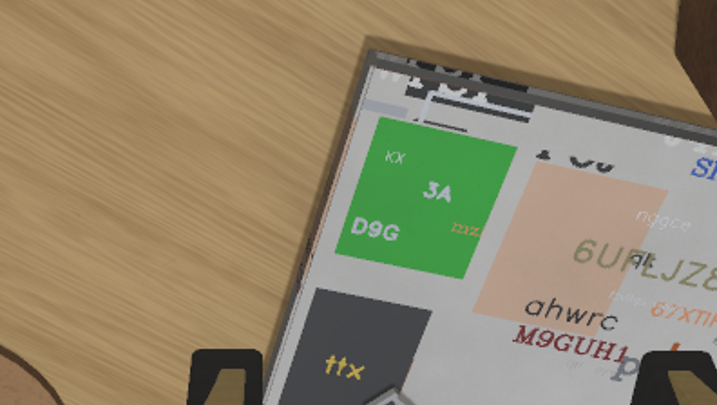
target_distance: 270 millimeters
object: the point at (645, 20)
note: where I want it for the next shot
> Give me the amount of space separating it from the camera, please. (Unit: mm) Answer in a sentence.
The z-distance from the camera to the point at (645, 20) is 321 millimeters.
